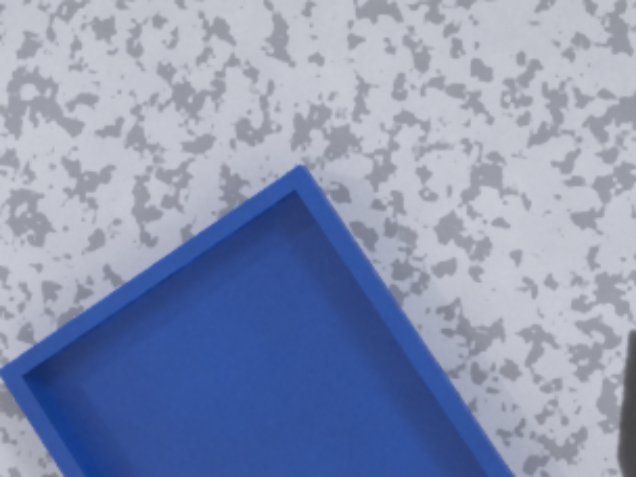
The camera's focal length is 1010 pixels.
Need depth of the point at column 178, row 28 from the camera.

0.367 metres

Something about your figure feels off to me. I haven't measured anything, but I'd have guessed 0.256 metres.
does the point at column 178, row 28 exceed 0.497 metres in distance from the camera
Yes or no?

no

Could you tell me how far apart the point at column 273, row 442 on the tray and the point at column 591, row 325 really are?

0.119 metres

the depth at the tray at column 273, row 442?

0.364 metres

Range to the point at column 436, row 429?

0.357 metres

